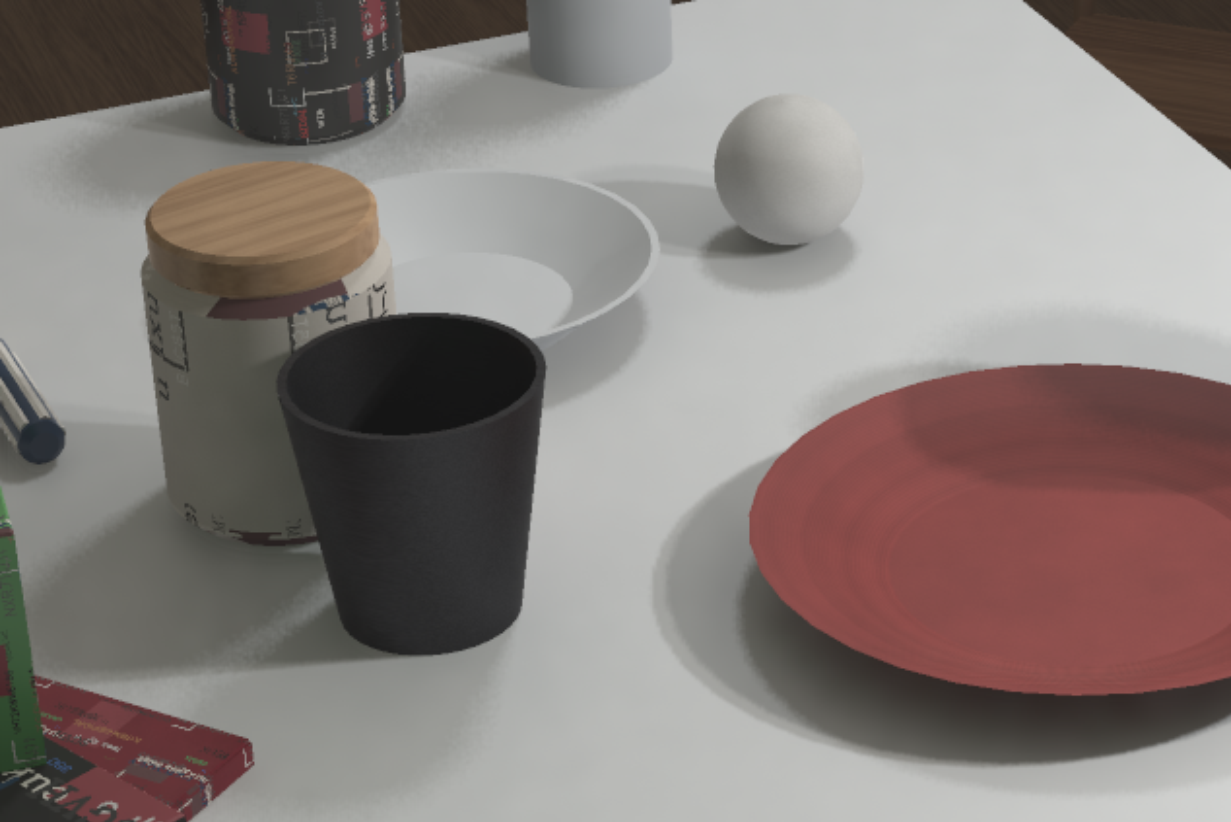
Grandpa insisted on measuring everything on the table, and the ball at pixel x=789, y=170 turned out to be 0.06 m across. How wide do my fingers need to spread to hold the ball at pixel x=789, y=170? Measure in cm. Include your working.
Physical size ≈ 6.0 cm, as given
There's nothing to calculate: the width is 6.0 cm.
